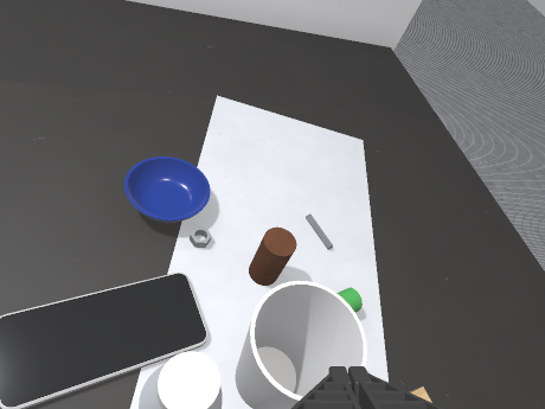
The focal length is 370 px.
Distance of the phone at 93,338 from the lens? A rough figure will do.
30cm

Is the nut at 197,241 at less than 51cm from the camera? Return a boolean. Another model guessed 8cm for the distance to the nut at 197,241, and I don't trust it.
True

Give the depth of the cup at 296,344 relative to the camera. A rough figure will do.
32cm

